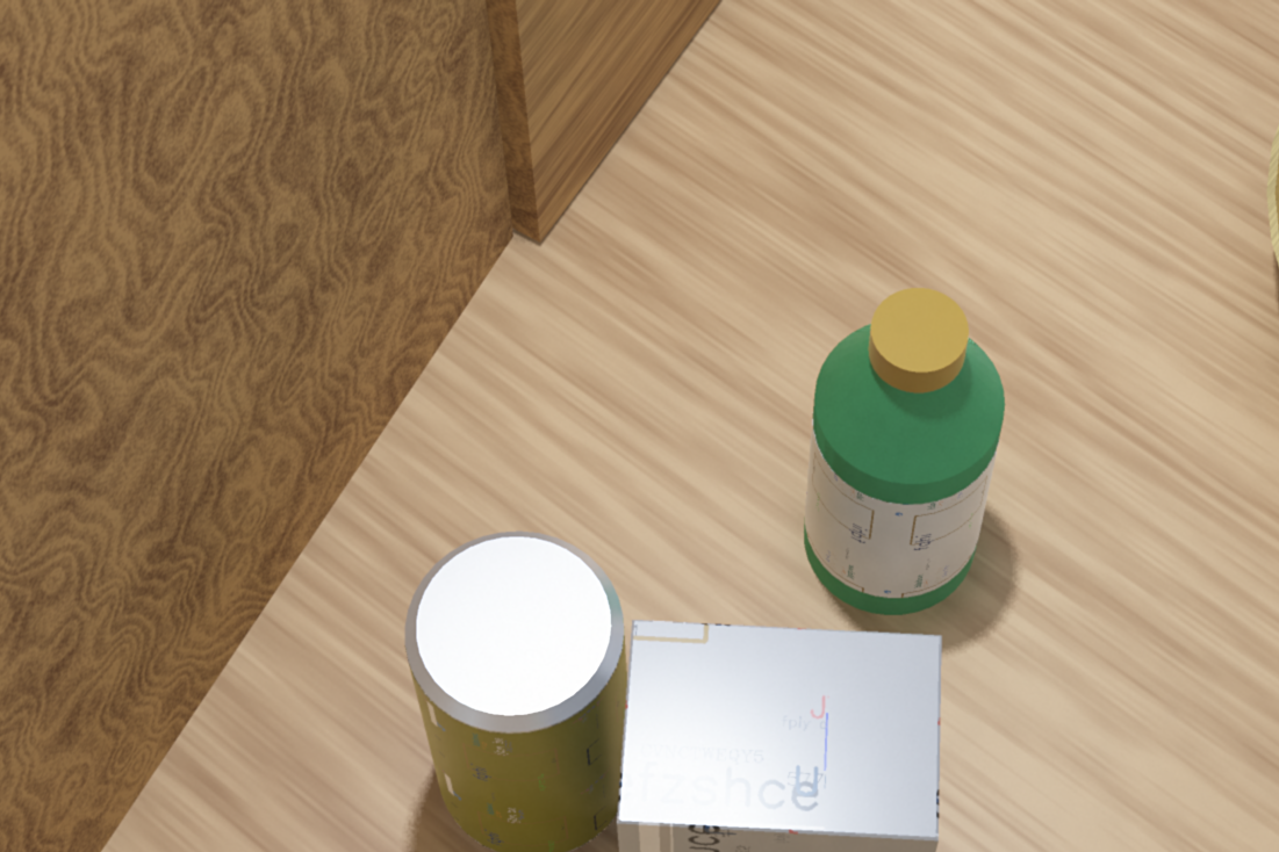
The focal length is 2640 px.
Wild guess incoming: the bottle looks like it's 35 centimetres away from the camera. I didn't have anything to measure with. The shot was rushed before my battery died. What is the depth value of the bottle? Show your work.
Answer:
Real span ≈ 5.9 cm
Edge pixels: (811, 442), (994, 460)
Span in the image = √((994 - 811)² + (460 - 442)²) = 184 px
Distance = focal length · real span / span in the image = 2640 · 5.9 / 184 = 84.7 cm
